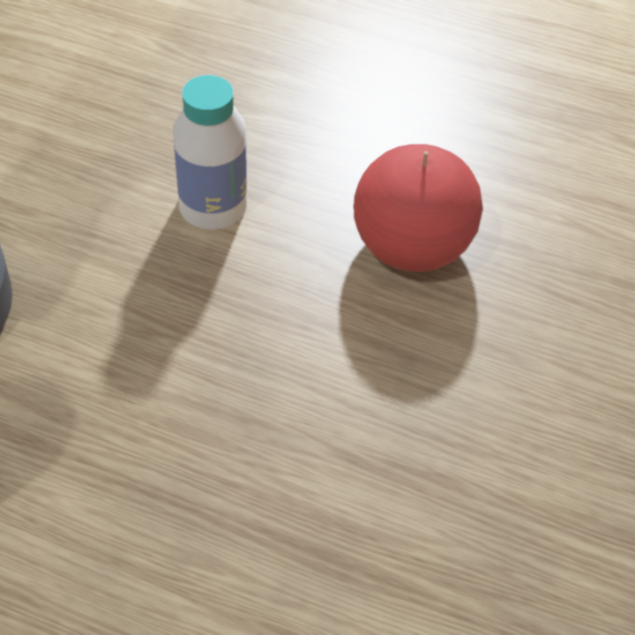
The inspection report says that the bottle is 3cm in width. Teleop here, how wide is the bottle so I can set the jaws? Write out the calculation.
Actual span = 3.0 cm (from the question)
No estimate is needed, so the answer is 3.0 cm.
